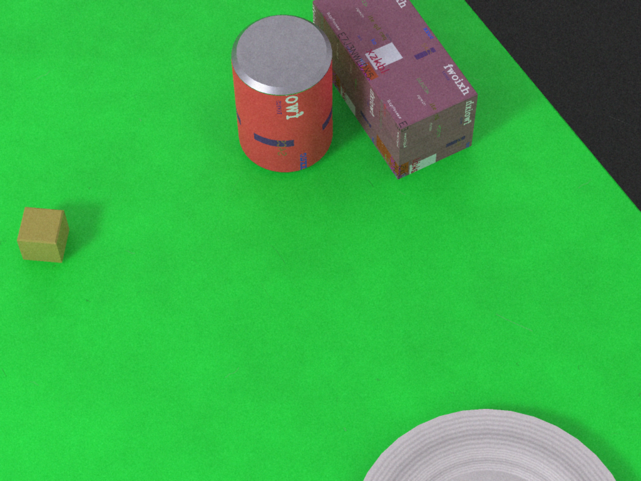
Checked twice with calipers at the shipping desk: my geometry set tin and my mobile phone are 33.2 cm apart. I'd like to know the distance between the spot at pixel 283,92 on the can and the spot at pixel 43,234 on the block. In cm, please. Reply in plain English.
Approximately 20.8 cm.
